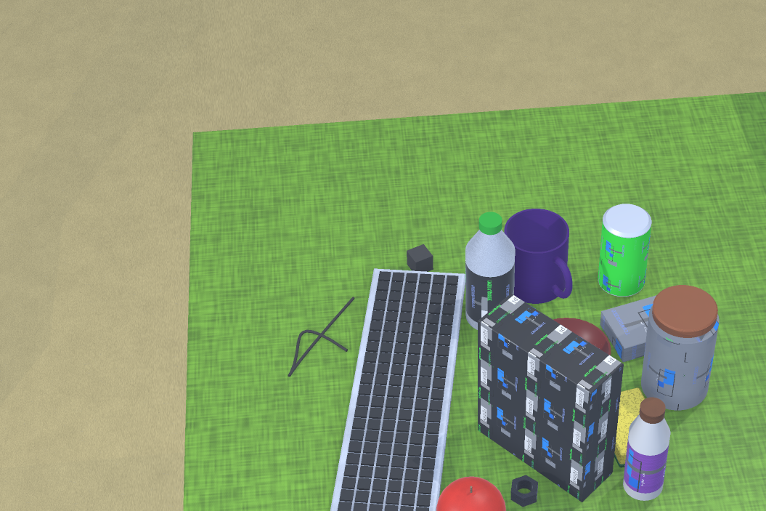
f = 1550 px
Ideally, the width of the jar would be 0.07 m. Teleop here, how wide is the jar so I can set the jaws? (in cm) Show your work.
Depth ≈ 195.6 cm
Opposite edges: (646, 343), (713, 351)
Size in pixels = √((713 - 646)² + (351 - 343)²) = 67 px
Real size = depth × size in pixels / focal length = 195.6 × 67 / 1550 = 8.5 cm
